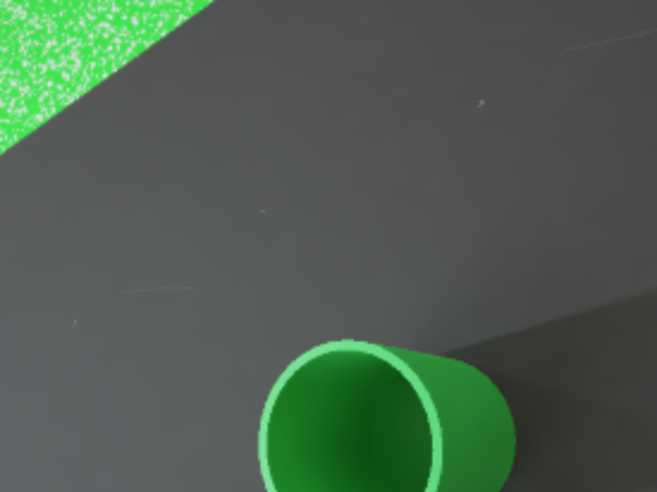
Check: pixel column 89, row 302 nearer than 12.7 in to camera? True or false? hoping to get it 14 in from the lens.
False
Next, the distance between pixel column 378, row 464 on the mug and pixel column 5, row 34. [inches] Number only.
65.5
